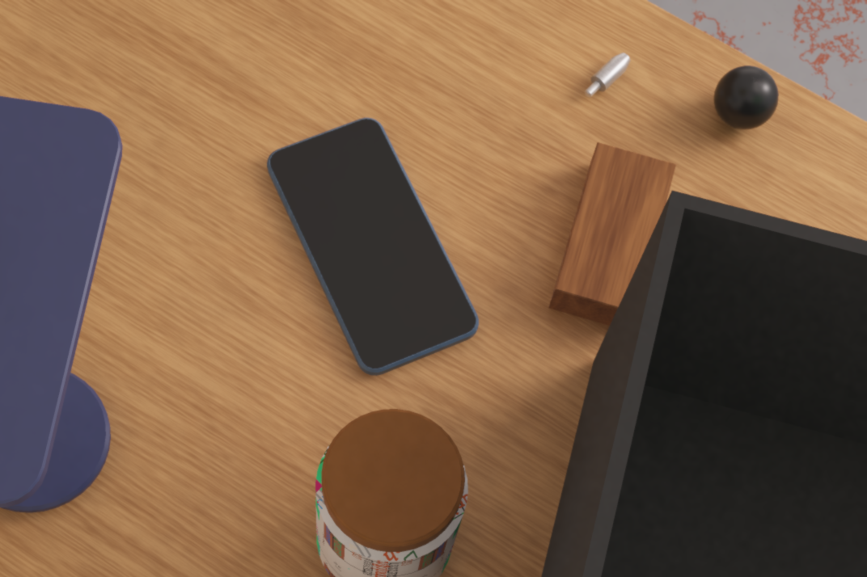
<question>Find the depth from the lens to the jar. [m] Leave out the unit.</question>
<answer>0.74</answer>
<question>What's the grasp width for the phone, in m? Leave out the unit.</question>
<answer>0.078</answer>
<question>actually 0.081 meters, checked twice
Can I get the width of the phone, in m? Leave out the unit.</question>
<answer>0.081</answer>
